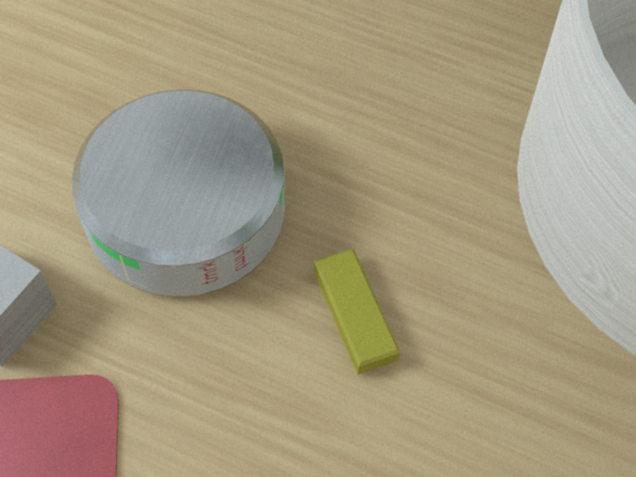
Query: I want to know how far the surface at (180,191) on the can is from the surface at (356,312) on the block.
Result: ~84 mm
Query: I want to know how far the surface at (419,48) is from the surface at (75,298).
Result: ~201 mm
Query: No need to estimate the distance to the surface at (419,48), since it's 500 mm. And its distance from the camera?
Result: 500 mm
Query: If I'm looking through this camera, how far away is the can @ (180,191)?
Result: ~408 mm
